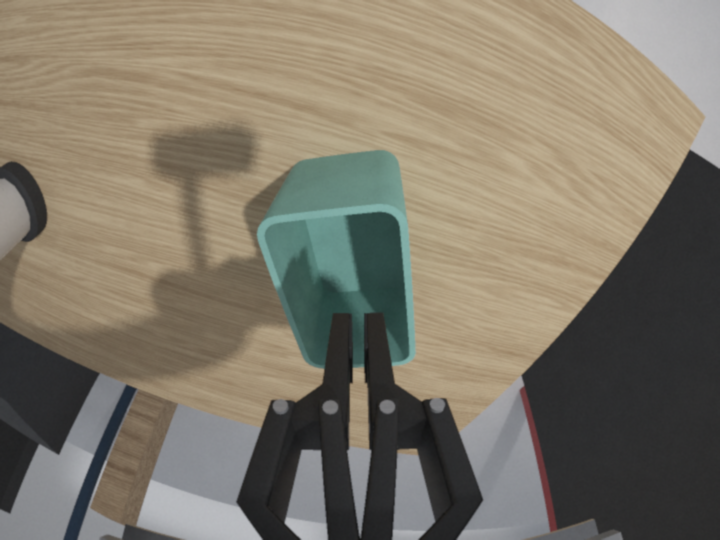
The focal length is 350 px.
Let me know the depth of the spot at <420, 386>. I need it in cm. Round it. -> 38
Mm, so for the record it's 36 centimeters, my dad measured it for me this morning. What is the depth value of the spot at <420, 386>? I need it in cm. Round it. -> 36
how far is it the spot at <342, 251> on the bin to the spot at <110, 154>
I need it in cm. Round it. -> 20
